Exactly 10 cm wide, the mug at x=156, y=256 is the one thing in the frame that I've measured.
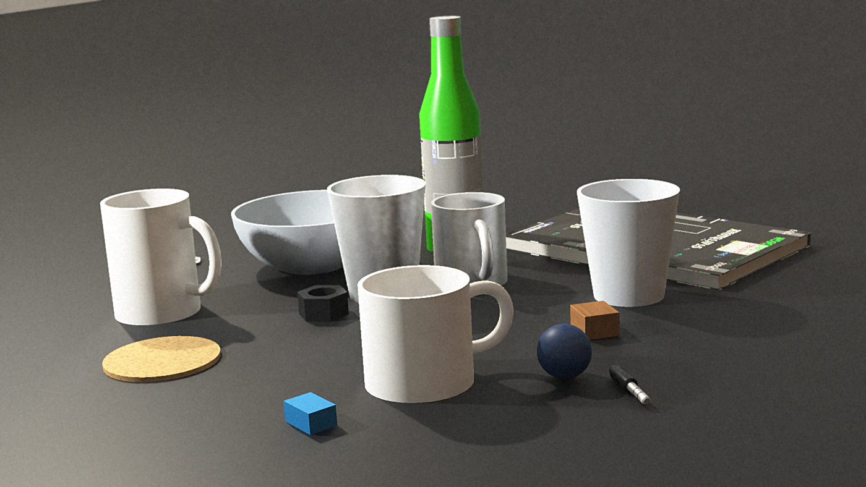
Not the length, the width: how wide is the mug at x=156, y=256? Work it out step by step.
True size = 10.0 cm (your figure)
Answer: 10.0 cm
